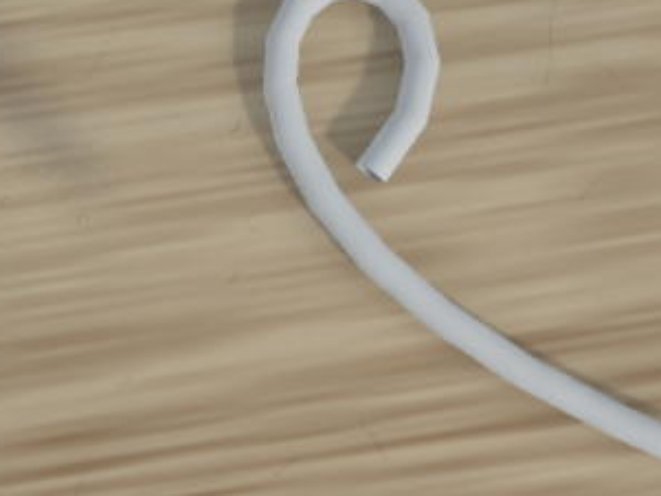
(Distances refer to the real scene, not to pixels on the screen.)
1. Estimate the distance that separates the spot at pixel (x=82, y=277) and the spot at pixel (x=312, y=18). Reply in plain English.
Straight line: 6.8 cm.
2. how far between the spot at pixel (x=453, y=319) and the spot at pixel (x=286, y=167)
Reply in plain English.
4.4 cm or so.
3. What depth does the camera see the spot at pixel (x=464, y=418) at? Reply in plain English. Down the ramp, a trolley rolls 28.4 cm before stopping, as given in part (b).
17.3 cm from the camera.
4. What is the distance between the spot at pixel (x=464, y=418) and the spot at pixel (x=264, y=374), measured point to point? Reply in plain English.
They're about 4.1 cm apart.
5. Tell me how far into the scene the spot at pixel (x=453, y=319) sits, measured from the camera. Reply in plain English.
About 16.7 cm.
